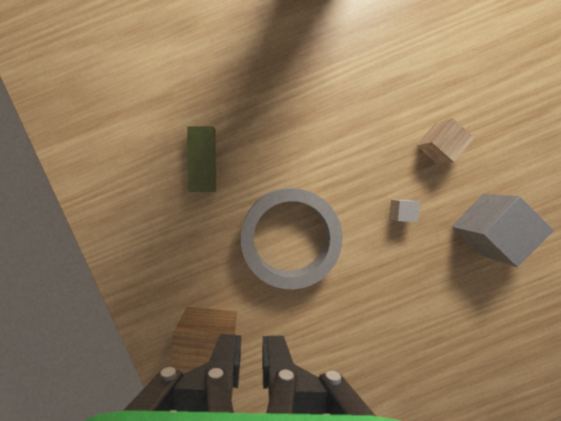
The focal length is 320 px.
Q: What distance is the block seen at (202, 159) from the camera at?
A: The depth is 12 inches.
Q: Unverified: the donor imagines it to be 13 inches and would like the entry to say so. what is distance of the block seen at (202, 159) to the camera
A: Depth: 12 inches.
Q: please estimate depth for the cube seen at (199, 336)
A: 11 inches from the camera.
